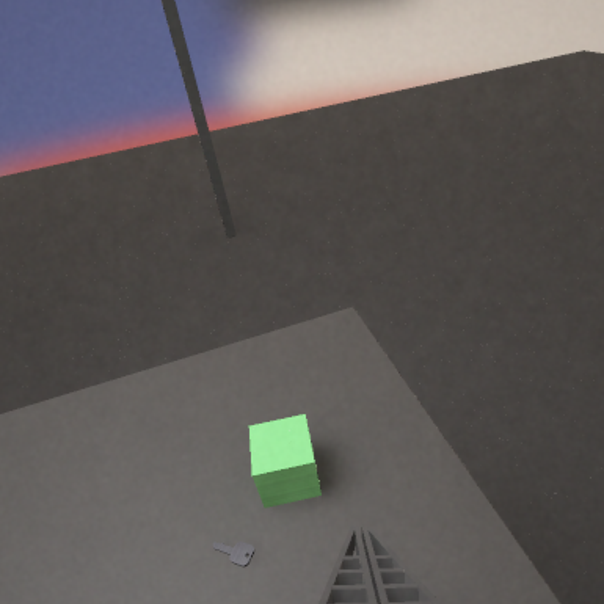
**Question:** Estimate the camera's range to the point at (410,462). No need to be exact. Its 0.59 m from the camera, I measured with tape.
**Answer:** 0.59 m.

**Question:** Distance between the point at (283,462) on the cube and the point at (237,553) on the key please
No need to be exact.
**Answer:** 0.12 m.

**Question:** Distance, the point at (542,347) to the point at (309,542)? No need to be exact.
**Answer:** 1.85 m.

